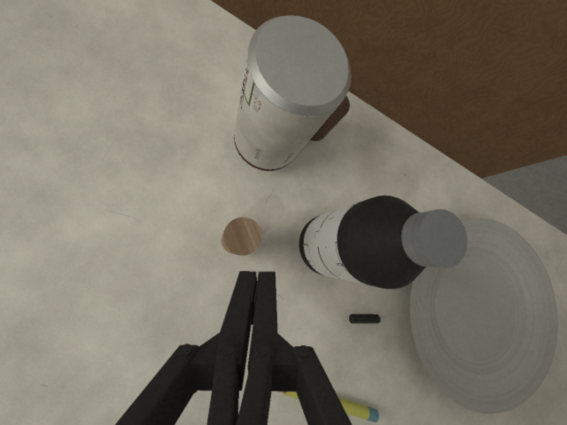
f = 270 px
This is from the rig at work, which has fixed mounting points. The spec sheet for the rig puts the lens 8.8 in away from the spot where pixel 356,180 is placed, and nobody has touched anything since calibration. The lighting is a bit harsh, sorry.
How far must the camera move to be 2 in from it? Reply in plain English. Going by the figure you gave, it's 6.8 in.
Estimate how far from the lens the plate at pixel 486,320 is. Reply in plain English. Depth: 9.2 in.
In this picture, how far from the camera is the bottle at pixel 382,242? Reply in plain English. 4.6 in from the camera.
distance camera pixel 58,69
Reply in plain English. 7 in from the camera.
